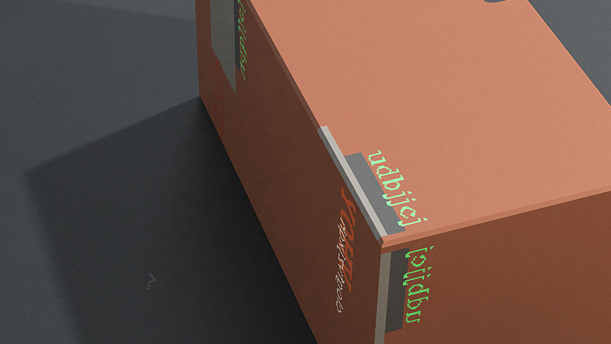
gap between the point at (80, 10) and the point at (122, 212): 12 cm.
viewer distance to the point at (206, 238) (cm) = 50
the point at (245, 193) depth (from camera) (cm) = 52
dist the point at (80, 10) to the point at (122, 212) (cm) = 12
